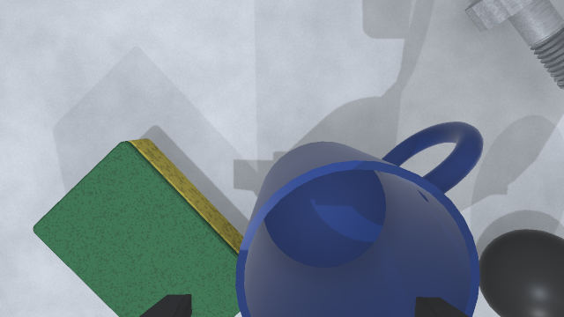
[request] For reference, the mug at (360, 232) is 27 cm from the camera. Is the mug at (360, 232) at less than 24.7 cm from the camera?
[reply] nope
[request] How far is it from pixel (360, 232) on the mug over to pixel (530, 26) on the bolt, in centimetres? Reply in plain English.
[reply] Between pixel (360, 232) on the mug and pixel (530, 26) on the bolt, the distance is 16.6 cm.
